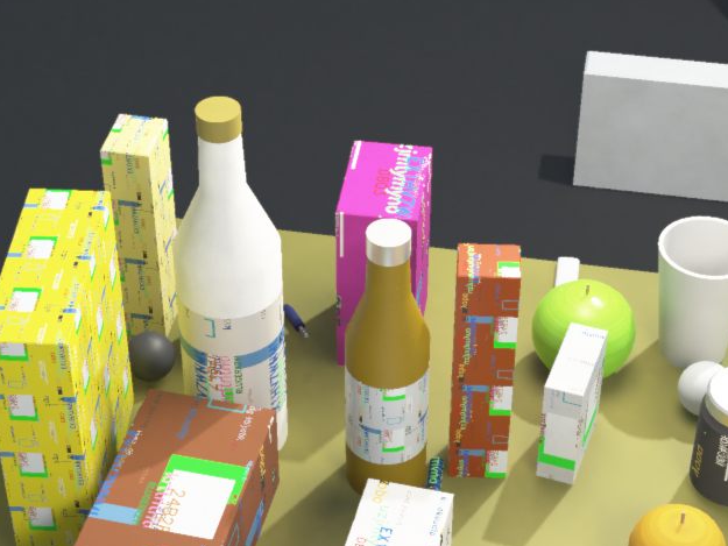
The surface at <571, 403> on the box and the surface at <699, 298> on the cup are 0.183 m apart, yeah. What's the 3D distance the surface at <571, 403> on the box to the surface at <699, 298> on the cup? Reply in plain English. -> It comes to 0.183 m.
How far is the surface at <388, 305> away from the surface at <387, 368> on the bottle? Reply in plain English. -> I get 0.055 m.
